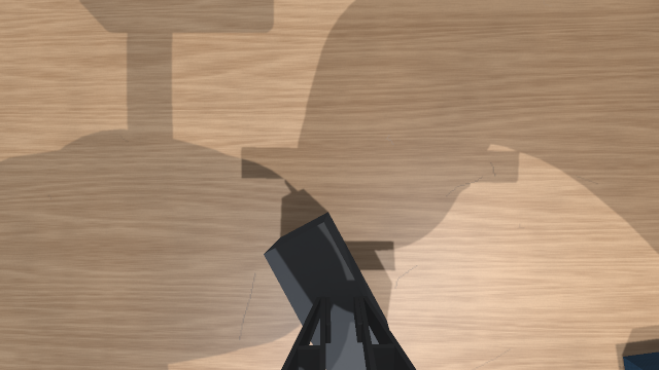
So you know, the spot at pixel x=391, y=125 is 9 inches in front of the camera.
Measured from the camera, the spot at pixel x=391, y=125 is 9 inches away.
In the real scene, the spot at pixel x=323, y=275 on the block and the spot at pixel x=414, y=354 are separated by 4 inches, point to point.
